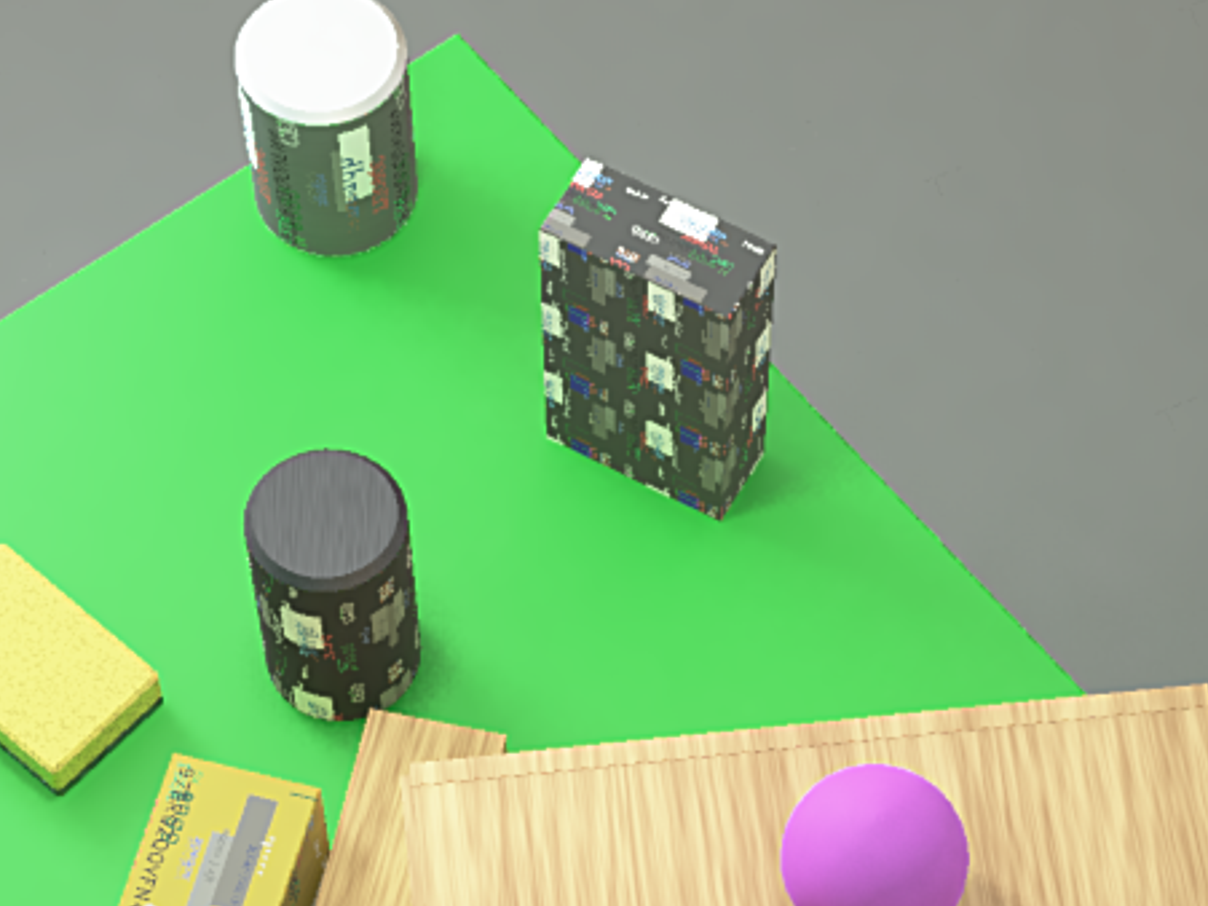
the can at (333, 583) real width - 0.06 m
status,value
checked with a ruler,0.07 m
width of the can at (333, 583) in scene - 0.07 m
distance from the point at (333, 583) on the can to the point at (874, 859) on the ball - 0.41 m
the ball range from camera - 1.41 m
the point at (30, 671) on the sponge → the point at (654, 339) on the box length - 0.33 m
